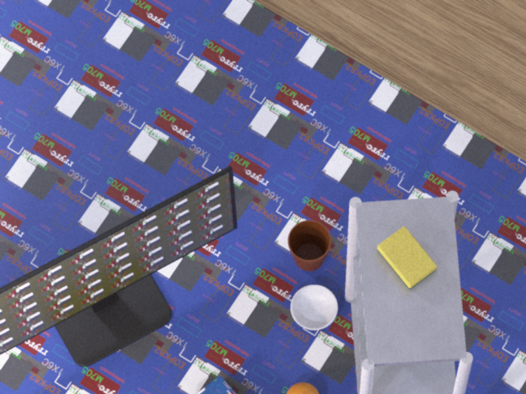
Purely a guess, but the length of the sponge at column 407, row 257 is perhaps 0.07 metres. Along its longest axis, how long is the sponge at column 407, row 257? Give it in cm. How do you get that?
Depth ≈ 478.9 cm
Opposite edges: (389, 236), (424, 278)
Size in pixels = sqrt((424 - 389)^2 + (278 - 236)^2) = 55 px
Focal length ≈ 2690 px
True size = depth * size in pixels / focal length = 478.9 * 55 / 2690 = 9.8 cm
